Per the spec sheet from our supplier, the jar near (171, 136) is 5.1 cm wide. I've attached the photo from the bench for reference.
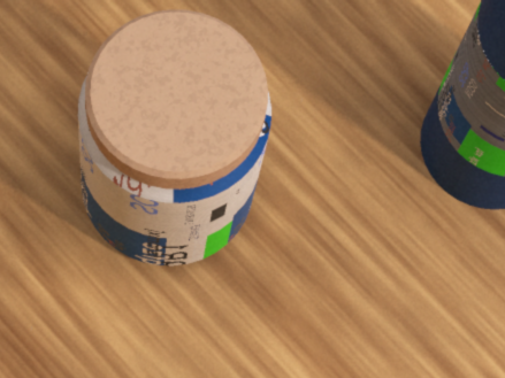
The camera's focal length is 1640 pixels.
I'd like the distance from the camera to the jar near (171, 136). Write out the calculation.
Real span = 5.1 cm, as given
Opposite edges: (79, 137), (267, 137)
Apparent span = 267 - 79 = 188 px
Distance = focal length * real span / apparent span = 1640 * 5.1 / 188 = 44.5 cm
